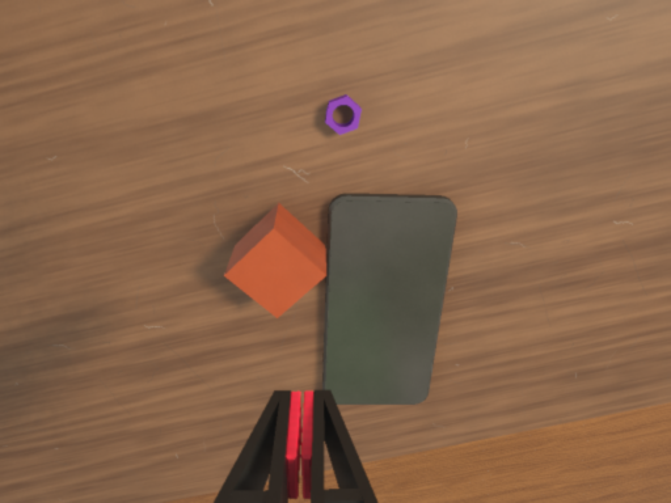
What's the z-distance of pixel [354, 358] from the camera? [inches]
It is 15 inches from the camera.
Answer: 15 inches
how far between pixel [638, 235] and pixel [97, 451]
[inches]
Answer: 19.4 inches
